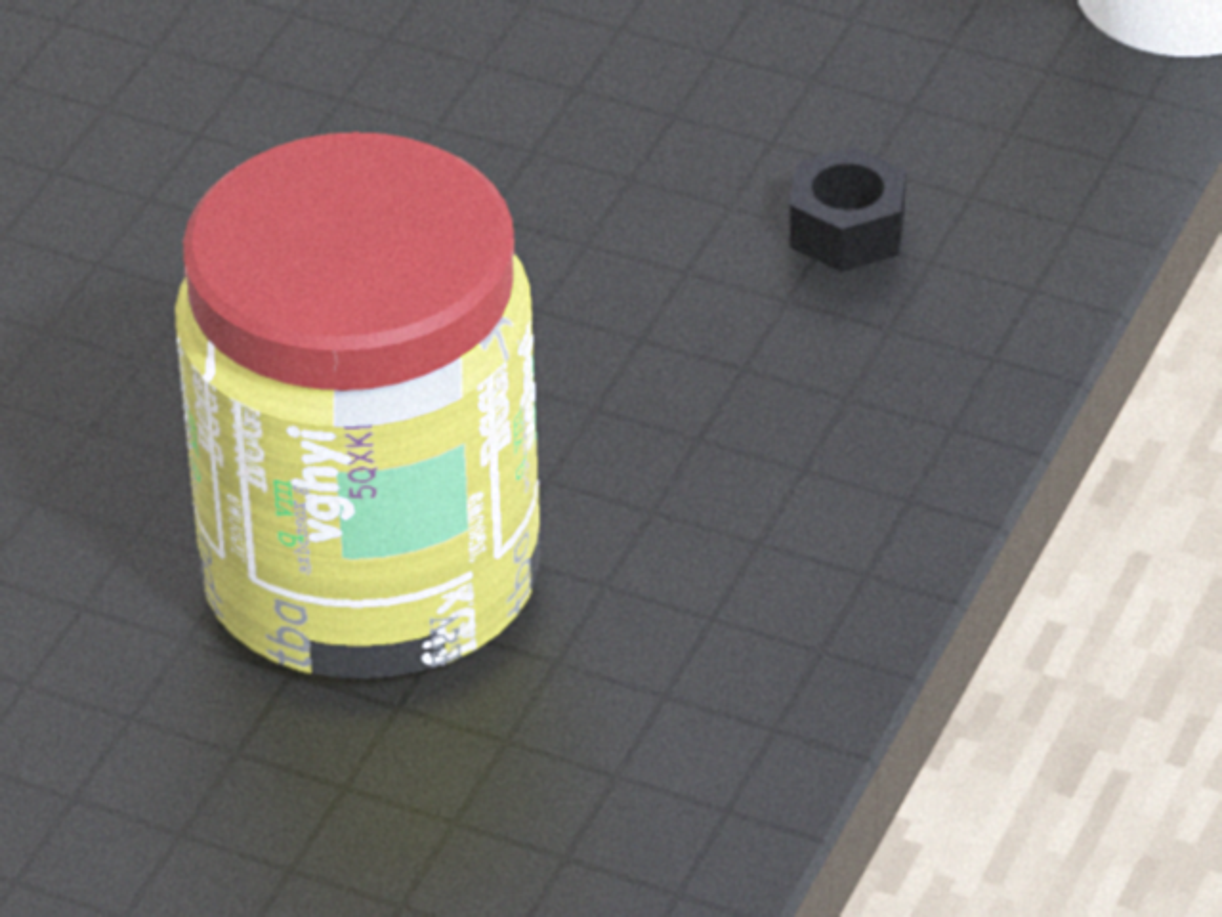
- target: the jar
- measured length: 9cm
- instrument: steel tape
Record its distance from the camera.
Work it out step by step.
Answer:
Real size = 9.0 cm (from the question)
Edge pixels: (345, 133), (368, 677)
Size in the image = √((368 - 345)² + (677 - 133)²) = 544 px
Focal length ≈ 5340 px
Distance from the camera = focal length × real size / size in the image = 5340 × 9.0 / 544 = 88.3 cm
